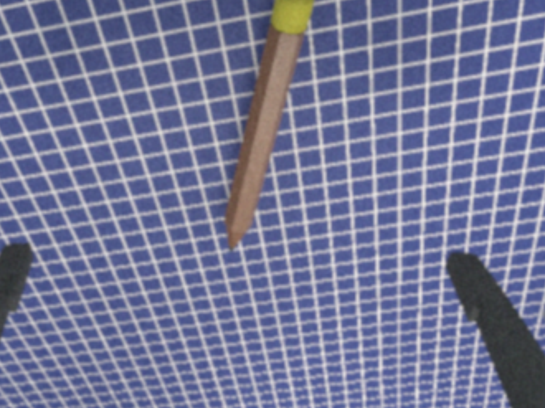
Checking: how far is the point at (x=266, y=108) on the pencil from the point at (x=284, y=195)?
45 mm
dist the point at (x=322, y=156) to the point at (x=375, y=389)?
146 mm
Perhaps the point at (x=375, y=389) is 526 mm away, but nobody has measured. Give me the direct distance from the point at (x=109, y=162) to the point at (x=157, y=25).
52 mm
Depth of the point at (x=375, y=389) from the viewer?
297 mm
